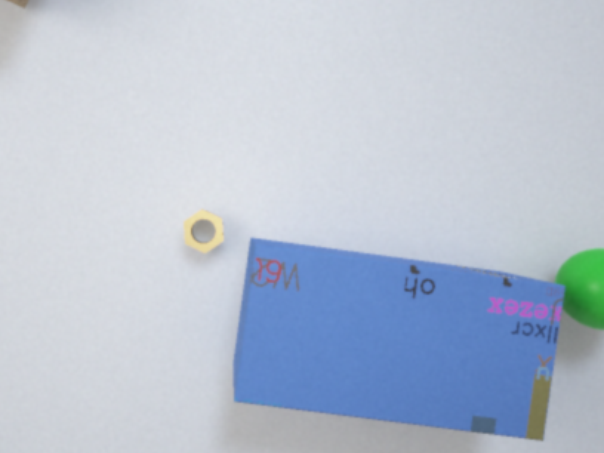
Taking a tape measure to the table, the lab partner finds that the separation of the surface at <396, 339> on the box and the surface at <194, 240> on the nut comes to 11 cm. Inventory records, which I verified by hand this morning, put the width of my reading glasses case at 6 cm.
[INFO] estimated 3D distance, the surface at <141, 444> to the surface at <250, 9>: 24 cm
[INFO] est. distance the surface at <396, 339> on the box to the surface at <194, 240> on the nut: 11 cm
